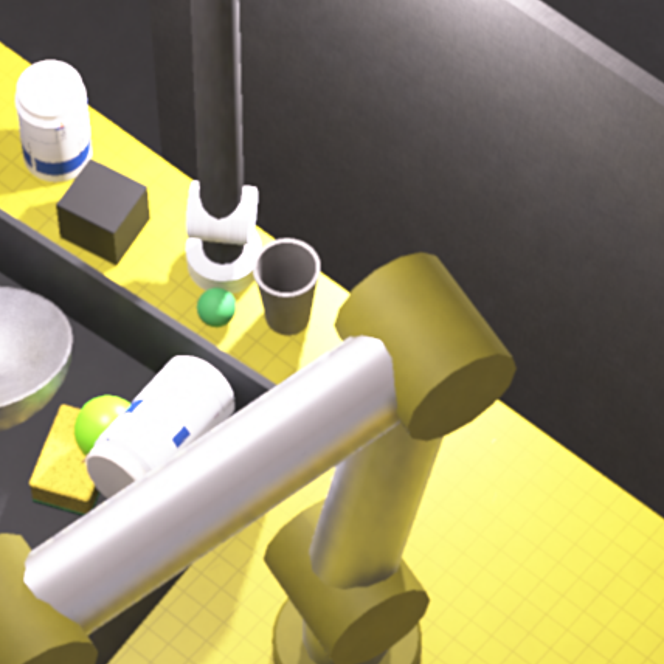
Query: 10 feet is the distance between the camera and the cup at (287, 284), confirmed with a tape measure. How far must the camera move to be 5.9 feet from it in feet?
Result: 4.1 feet
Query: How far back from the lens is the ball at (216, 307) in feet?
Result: 9.9 feet
